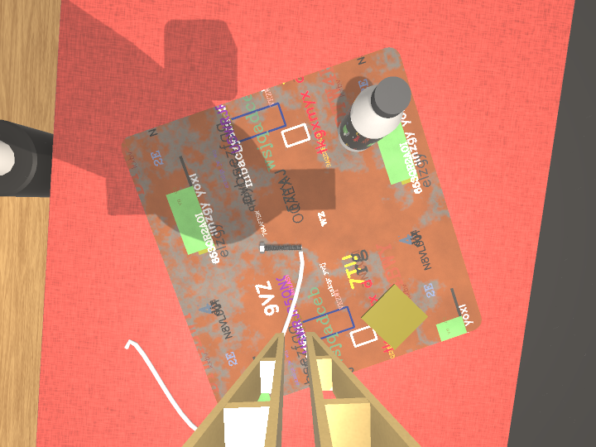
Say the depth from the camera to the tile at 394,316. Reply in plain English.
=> Estimated at 42.6 cm.
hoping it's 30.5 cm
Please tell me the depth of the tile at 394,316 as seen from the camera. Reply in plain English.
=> 42.6 cm or so.
